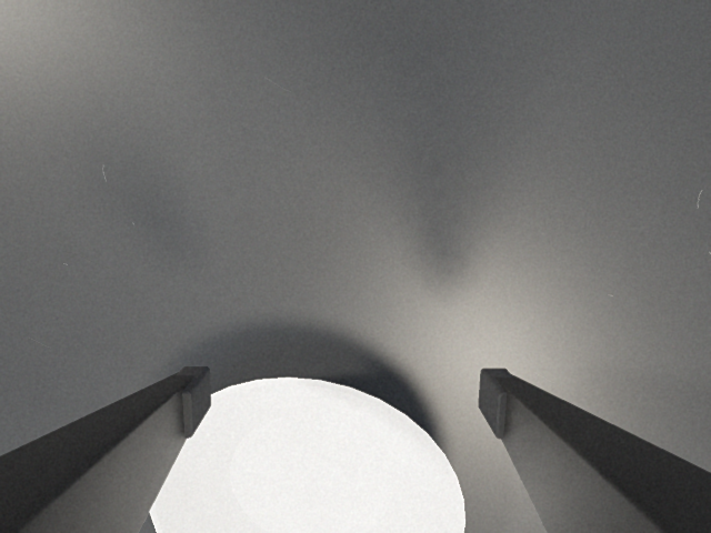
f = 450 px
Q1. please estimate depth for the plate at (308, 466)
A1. roughly 8.3 inches

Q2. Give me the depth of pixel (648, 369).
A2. roughly 7.4 inches

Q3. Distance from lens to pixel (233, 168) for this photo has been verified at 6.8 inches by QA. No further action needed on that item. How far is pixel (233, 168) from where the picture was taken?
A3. 6.8 inches

